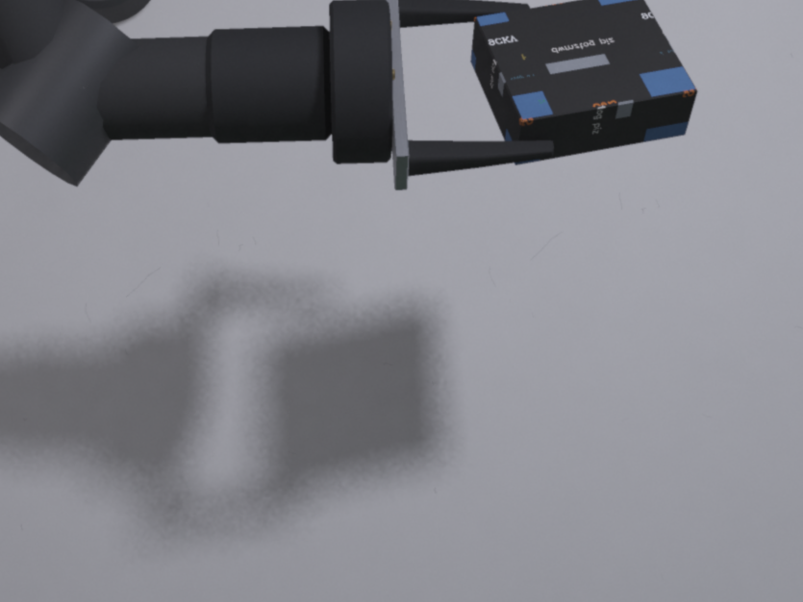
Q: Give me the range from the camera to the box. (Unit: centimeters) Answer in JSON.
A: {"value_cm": 56.6}
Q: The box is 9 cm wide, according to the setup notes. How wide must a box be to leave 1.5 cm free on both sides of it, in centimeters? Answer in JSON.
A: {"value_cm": 12}
